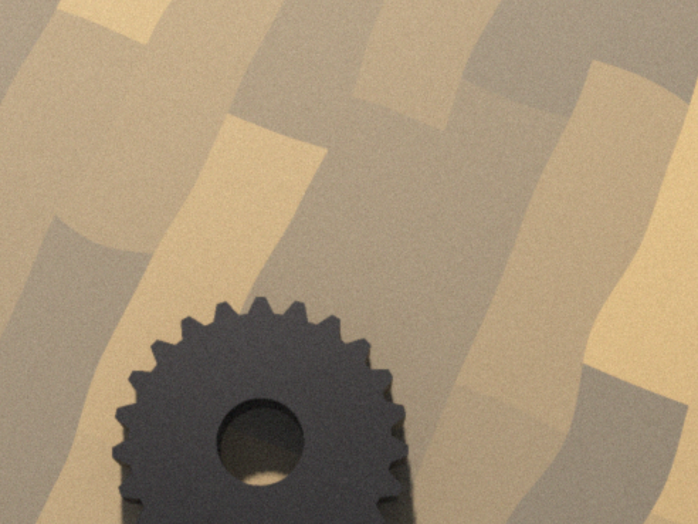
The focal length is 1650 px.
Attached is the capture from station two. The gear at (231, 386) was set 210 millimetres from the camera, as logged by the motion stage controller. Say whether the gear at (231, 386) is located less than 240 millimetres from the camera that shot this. Yes.
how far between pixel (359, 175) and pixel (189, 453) 46 millimetres.
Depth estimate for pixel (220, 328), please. 212 millimetres.
